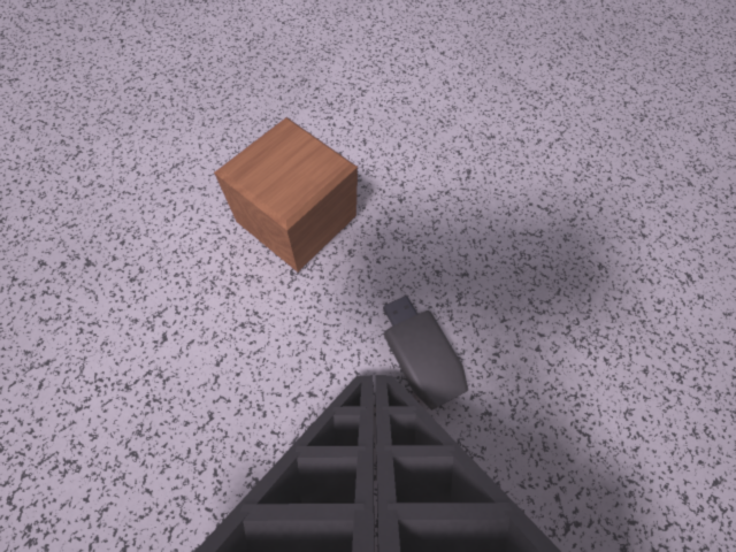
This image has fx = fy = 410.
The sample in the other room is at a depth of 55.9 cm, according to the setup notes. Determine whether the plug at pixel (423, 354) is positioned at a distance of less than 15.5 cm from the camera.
yes
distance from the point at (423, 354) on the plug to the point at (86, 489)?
From the point at (423, 354) on the plug to the point at (86, 489) it is 8.8 cm.
